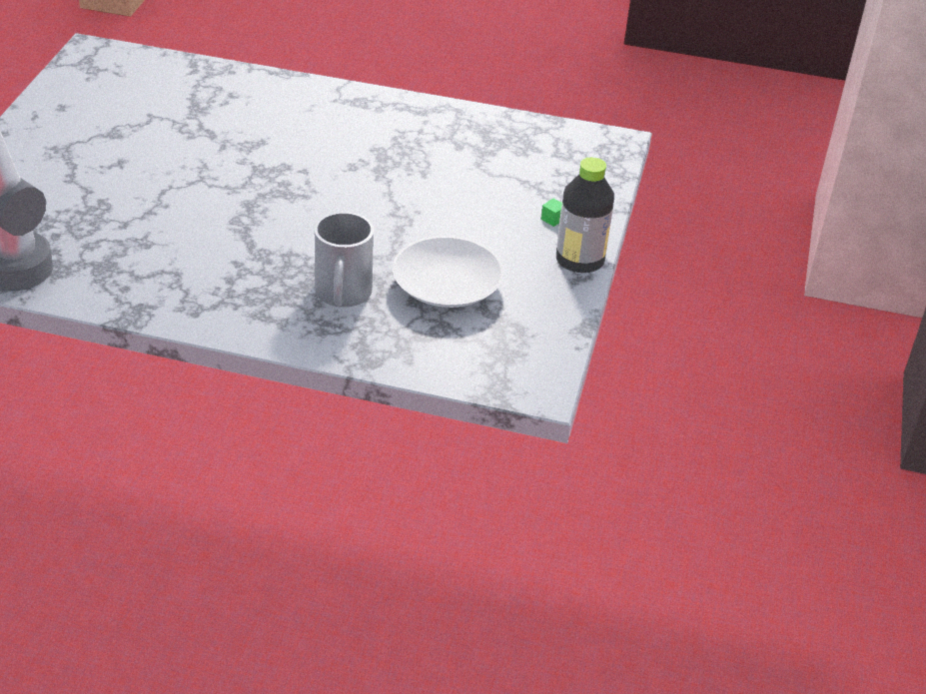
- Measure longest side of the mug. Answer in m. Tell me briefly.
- It measures roughly 0.11 metres.
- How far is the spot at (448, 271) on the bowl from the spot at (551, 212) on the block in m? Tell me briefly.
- Looks like 0.17 metres.
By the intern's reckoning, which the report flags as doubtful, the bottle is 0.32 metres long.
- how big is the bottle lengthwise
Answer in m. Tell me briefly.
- That's around 0.14 metres.
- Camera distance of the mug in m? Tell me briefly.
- 1.67 metres, roughly.
